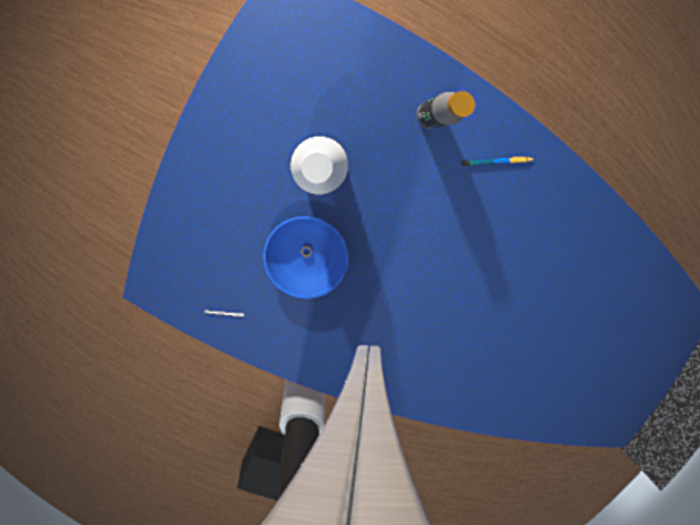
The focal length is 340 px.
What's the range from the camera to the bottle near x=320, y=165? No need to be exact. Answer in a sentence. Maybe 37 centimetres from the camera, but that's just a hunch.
The z-distance from the camera to the bottle near x=320, y=165 is 31 centimetres.
